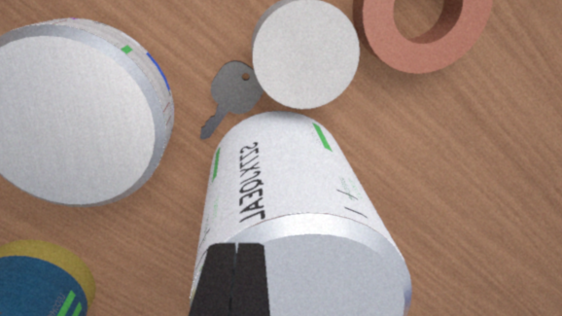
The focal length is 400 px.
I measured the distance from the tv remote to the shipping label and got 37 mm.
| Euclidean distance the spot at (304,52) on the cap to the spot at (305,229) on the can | 89 mm |
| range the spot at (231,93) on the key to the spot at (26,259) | 146 mm |
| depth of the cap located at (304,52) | 176 mm |
